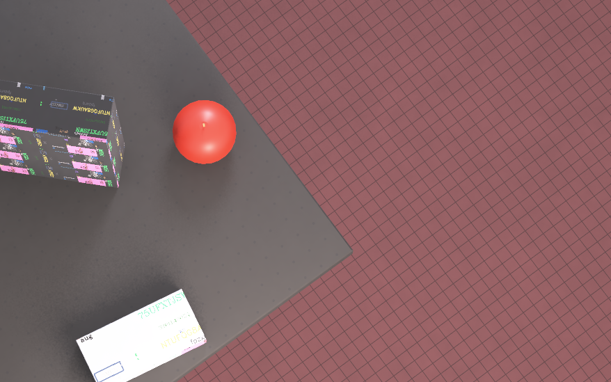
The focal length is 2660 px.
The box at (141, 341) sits 3.31 m from the camera.
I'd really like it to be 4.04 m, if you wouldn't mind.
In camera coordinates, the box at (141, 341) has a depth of 3.31 m.
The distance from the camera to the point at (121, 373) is 3.31 m.
